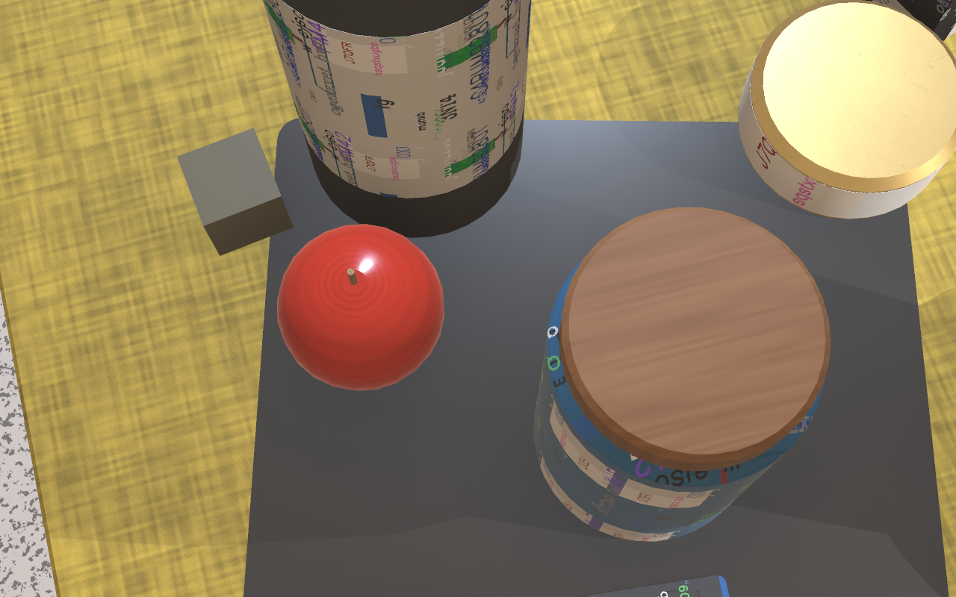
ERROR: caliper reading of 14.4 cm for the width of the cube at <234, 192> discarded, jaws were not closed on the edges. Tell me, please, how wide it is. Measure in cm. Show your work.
Distance from the camera ~ 48.0 cm
Endpoints: (195, 207), (274, 177)
Apparent size = sqrt((274 - 195)**2 + (207 - 177)**2) = 85 px
Focal length ~ 1260 px
True size = distance from the camera * apparent size / focal length = 48.0 * 85 / 1260 = 3.2 cm
